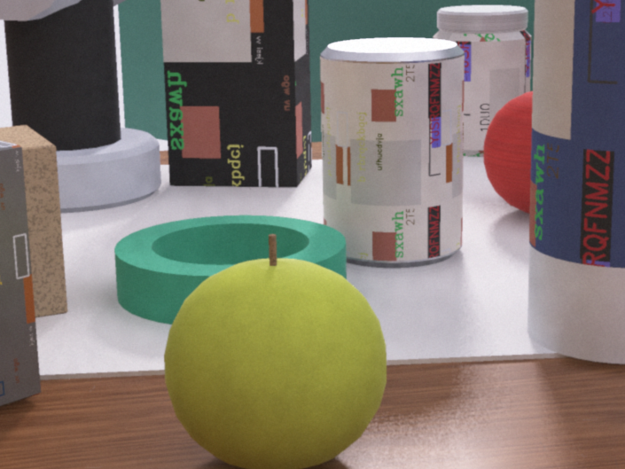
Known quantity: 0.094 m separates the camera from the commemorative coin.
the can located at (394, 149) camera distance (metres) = 0.623
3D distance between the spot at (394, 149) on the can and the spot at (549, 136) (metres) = 0.132
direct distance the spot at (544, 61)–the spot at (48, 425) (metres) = 0.238
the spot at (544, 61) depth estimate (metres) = 0.5
